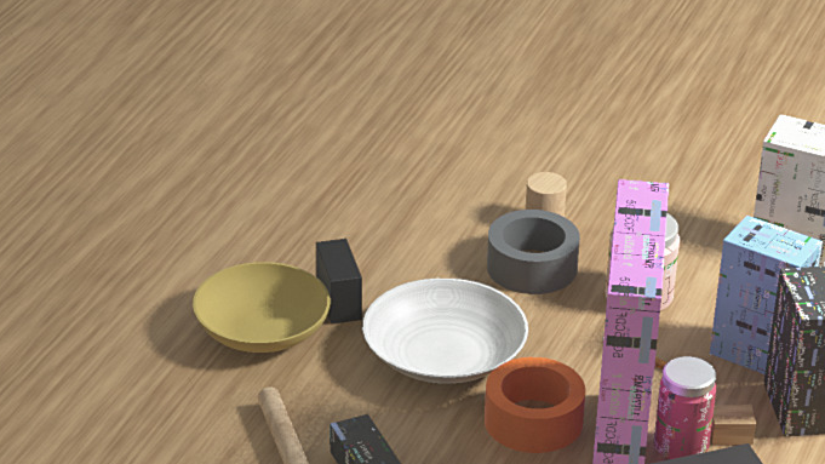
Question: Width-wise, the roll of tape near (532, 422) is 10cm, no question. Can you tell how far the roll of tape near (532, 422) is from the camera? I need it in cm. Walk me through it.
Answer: Physical span = 10.0 cm (from the question)
Edges: (485, 405), (584, 405)
Span in pixels = 584 - 485 = 99 px
Focal length ~ 2280 px
Depth = focal length * physical span / span in pixels = 2280 * 10.0 / 99 = 230.3 cm
